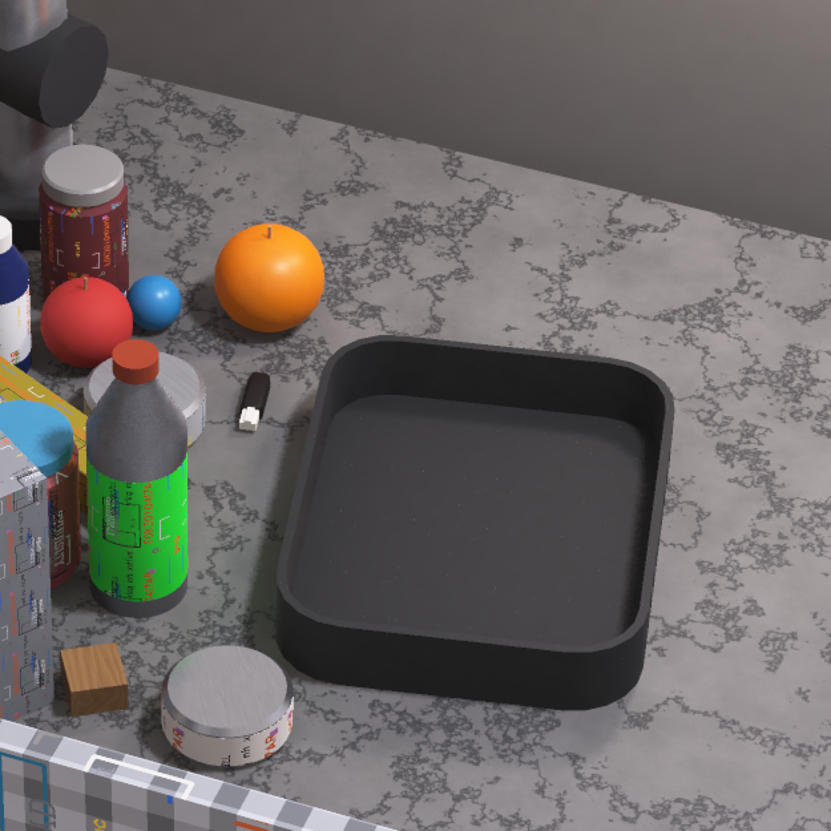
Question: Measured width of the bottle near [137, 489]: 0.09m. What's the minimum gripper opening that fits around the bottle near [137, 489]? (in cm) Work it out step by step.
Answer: True span ≈ 9.0 cm (from the question)
No estimate is needed, so the answer is 9.0 cm.
